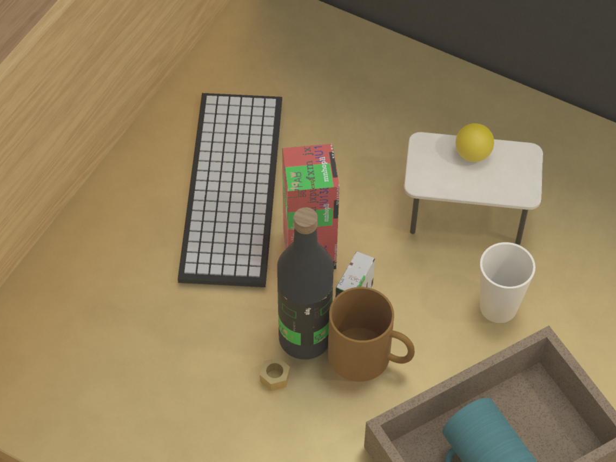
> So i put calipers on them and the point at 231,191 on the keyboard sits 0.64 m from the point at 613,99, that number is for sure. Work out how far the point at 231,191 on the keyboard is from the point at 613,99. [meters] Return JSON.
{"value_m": 0.64}
